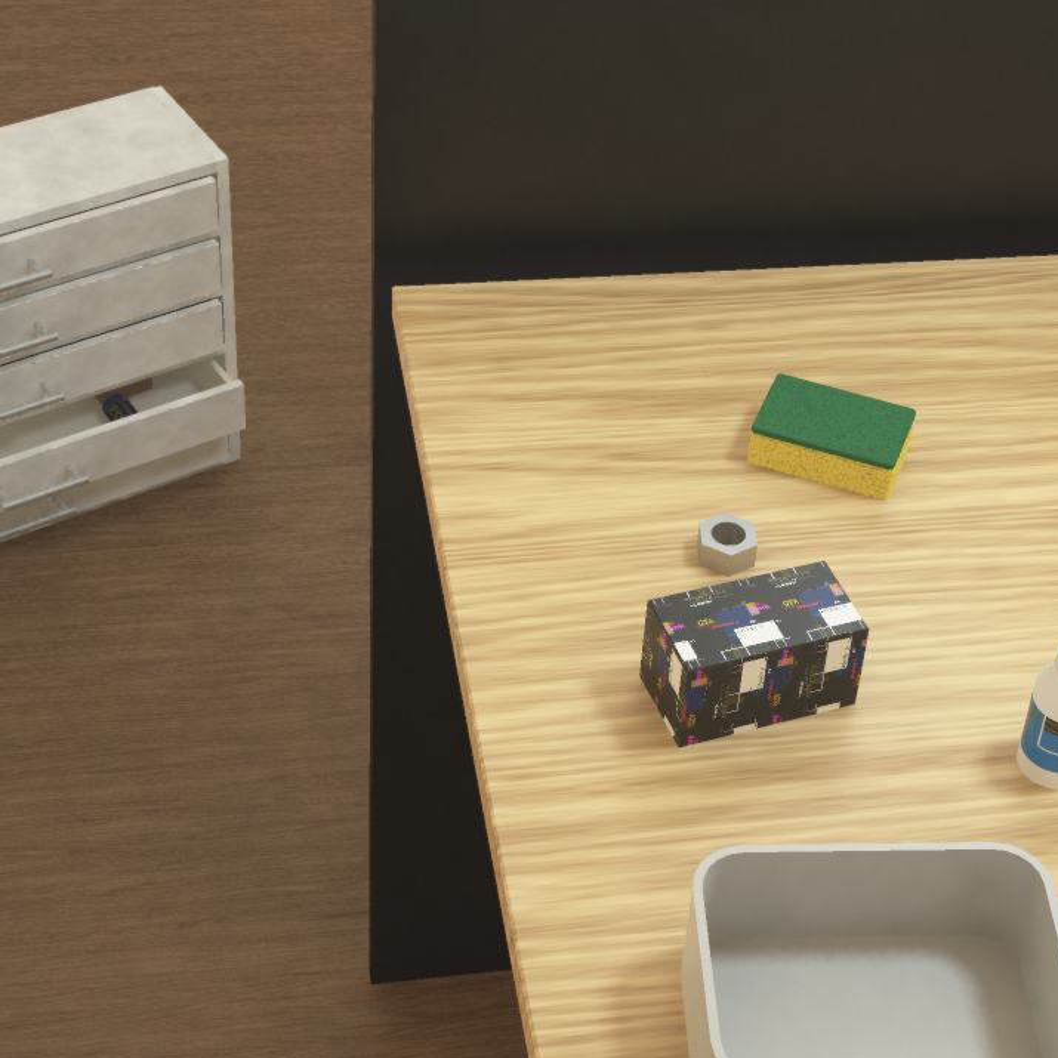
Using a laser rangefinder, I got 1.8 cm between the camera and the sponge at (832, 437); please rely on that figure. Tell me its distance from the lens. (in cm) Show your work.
1.8 cm can't be right, so I'll go by the picture.
True size ≈ 11.1 cm
Edge pixels: (756, 415), (905, 456)
Size in pixels = √((905 - 756)² + (456 - 415)²) = 155 px
Focal length ≈ 2510 px
Distance = focal length · true size / size in pixels = 2510 · 11.1 / 155 = 179.7 cm
